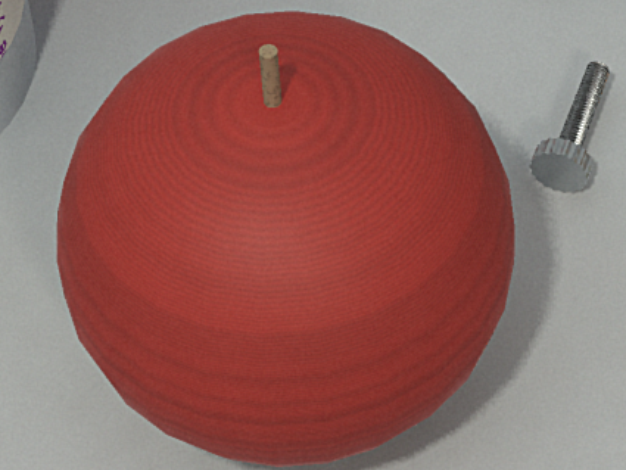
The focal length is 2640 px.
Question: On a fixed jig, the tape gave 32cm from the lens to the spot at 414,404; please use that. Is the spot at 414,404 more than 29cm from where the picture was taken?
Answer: yep

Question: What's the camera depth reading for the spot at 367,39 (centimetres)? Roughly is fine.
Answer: about 32cm

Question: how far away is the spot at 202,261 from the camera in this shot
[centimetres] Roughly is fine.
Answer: about 31cm

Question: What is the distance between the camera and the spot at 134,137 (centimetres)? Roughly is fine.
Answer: about 32cm

